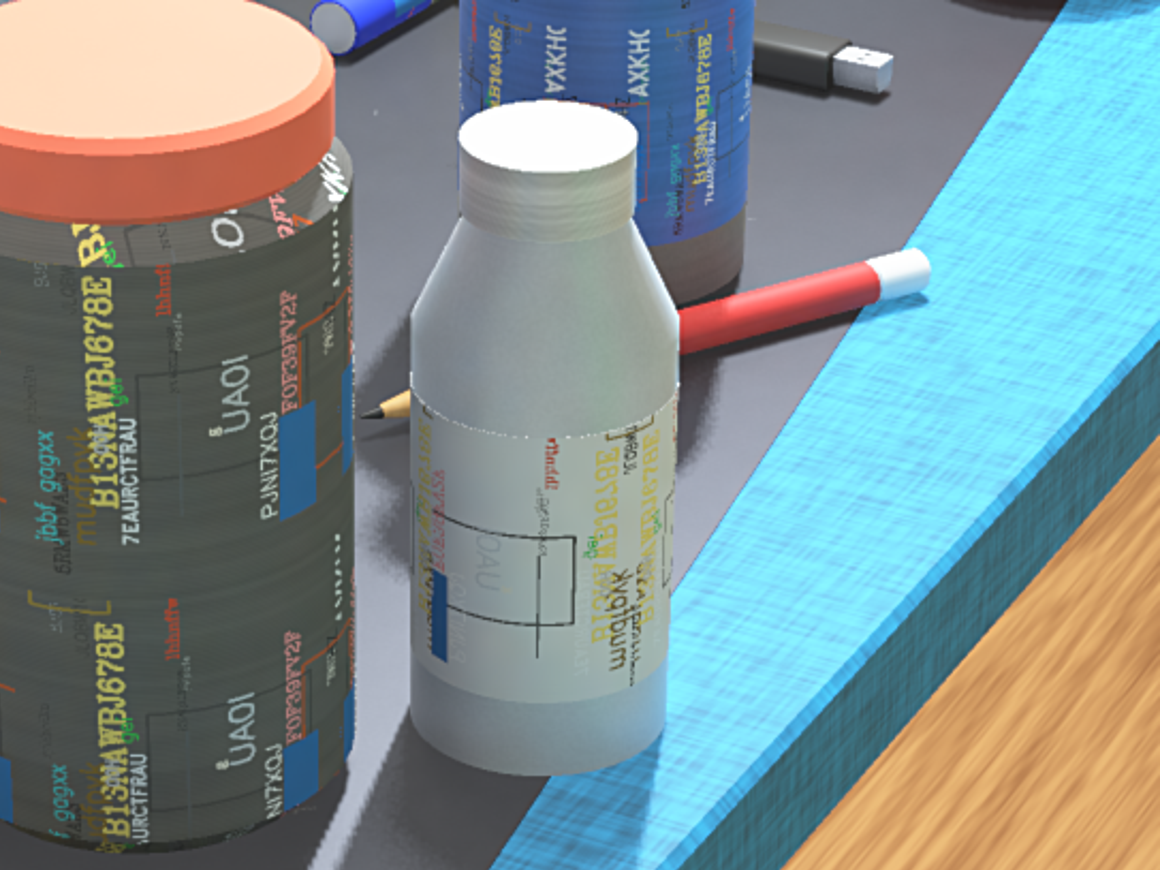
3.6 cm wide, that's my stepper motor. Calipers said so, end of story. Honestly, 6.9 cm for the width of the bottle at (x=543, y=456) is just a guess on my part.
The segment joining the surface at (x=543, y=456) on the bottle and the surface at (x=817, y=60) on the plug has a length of 32.8 cm.
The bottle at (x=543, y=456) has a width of 4.6 cm.
